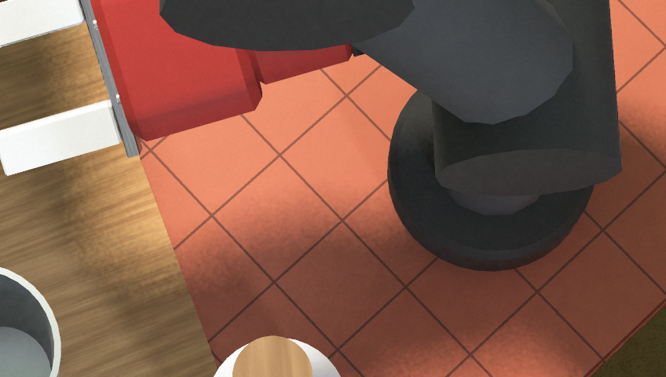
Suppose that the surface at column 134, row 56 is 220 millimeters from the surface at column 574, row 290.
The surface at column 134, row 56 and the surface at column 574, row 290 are 220 millimeters apart.
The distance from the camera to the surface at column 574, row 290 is 766 millimeters.
